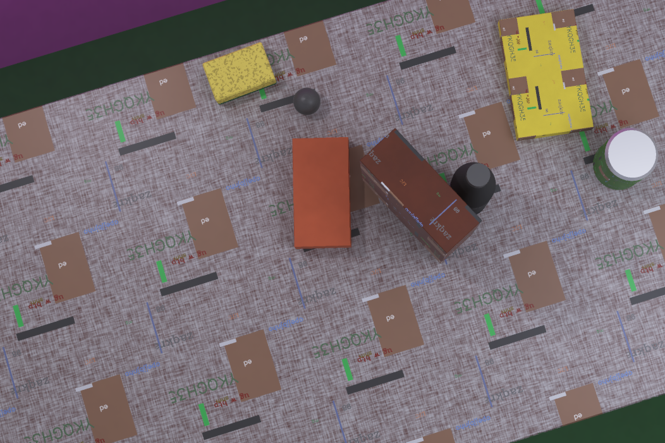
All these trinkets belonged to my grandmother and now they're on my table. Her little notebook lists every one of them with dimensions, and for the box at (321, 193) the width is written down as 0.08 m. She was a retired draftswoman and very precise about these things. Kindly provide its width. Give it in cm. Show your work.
True size ≈ 8.0 cm, as given
Answer: 8.0 cm
